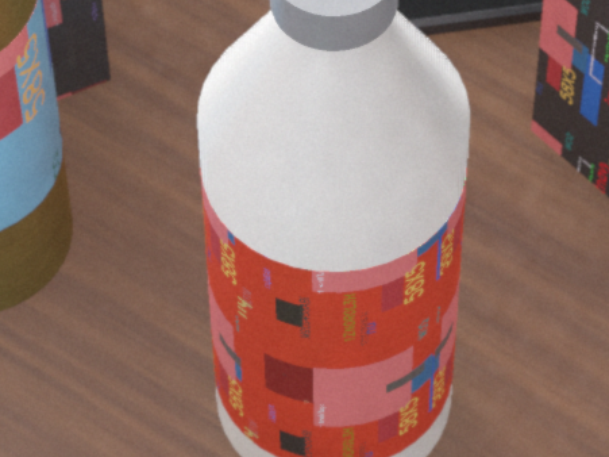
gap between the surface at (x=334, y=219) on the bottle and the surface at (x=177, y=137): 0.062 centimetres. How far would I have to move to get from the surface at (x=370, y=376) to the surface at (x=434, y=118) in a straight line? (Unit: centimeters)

8.9 centimetres.

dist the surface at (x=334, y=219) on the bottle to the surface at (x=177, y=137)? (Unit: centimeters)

About 18.9 centimetres, going by the photo. Is 0.062 centimetres a typo?

